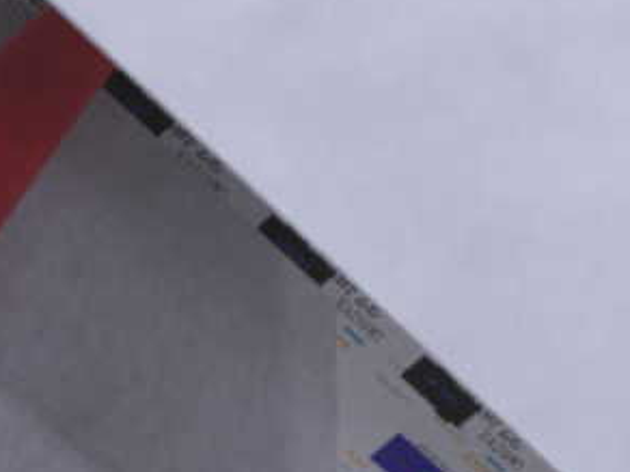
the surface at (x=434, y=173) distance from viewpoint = 13.9 inches.
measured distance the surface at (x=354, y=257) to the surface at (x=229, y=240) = 34.5 inches.
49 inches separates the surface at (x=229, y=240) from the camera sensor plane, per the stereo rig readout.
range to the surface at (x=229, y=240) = 49 inches.
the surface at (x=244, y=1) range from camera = 13.2 inches.
